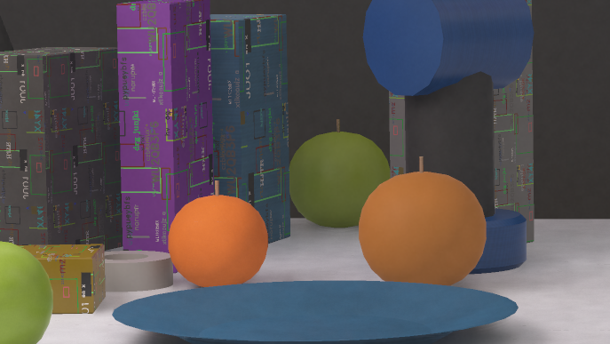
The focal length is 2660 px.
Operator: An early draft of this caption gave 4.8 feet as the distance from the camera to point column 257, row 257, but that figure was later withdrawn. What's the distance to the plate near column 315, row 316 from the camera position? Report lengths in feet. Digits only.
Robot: 5.2
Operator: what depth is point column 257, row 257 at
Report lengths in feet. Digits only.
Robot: 5.7
